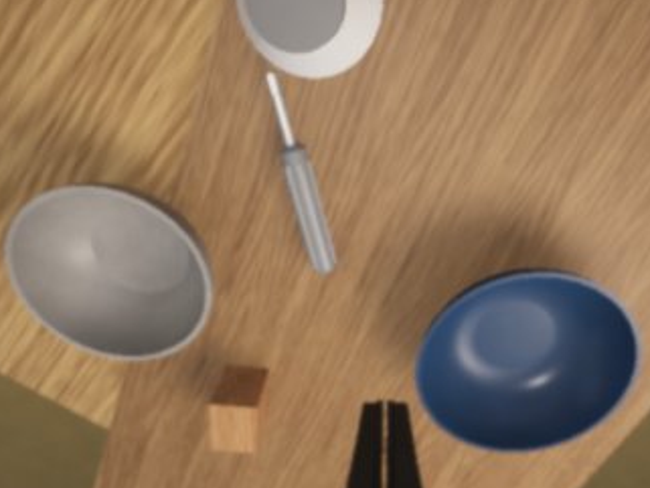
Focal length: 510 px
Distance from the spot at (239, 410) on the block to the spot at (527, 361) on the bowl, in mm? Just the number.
193
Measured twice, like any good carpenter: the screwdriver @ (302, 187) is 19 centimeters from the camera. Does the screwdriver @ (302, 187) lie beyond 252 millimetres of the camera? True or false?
False.
